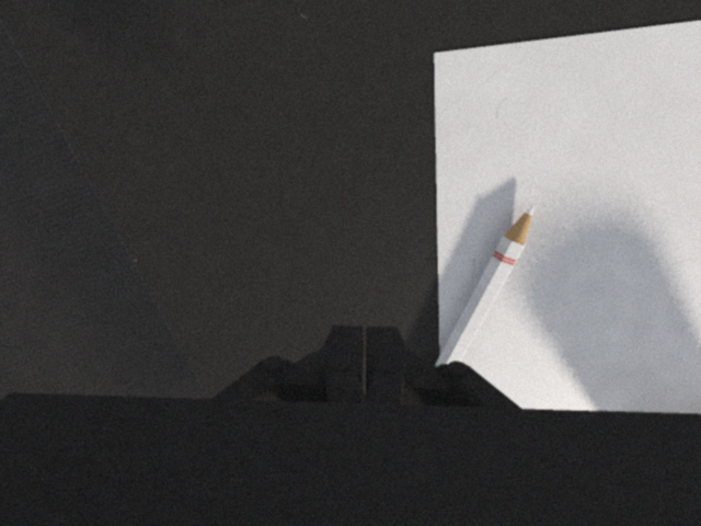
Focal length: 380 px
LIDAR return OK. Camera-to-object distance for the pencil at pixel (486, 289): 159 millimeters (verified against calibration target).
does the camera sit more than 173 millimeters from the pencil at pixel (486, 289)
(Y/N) N
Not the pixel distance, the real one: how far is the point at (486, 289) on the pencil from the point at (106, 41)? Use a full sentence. A straight line from the point at (486, 289) on the pencil to the point at (106, 41) would be 177 millimeters long.
